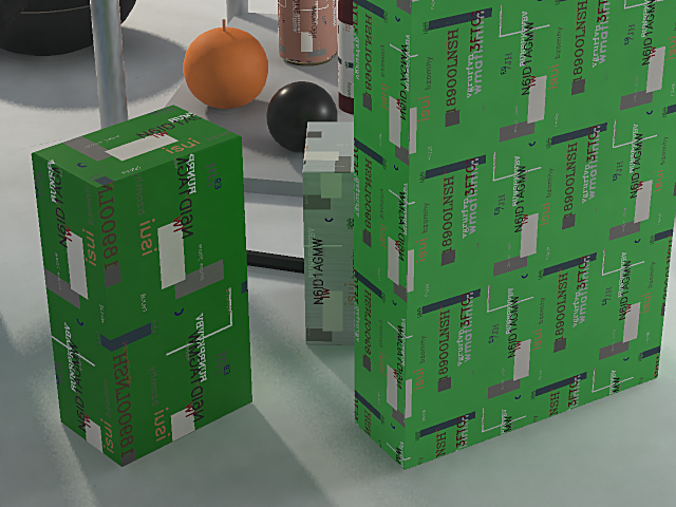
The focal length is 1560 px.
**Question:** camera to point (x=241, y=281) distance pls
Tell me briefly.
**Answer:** Close to 36.1 in.

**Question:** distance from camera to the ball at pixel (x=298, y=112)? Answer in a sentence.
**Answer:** It's 47.9 in away.

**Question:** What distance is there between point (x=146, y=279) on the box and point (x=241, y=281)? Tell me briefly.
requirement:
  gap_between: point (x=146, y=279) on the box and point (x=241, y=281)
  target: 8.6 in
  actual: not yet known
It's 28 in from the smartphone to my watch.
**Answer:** Roughly 2.8 in.

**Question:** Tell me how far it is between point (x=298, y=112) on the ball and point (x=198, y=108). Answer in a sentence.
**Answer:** The distance is about 5.8 in.

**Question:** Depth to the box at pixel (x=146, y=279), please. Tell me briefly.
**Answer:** Approximately 34 in.

